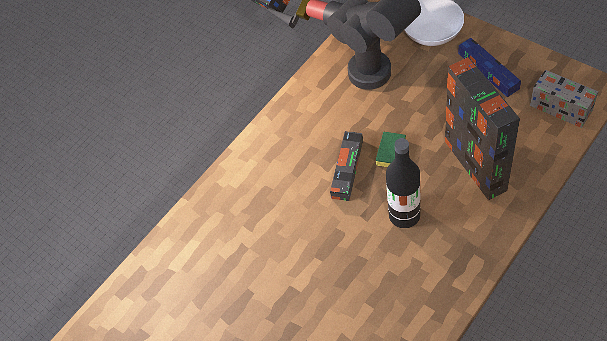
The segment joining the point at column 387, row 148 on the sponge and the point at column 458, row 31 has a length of 1.3 feet.
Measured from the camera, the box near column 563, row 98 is 6.3 feet away.
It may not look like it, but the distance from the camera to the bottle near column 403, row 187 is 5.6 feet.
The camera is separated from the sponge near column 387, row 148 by 6.4 feet.
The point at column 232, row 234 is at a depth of 6.3 feet.
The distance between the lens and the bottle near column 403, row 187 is 5.6 feet.
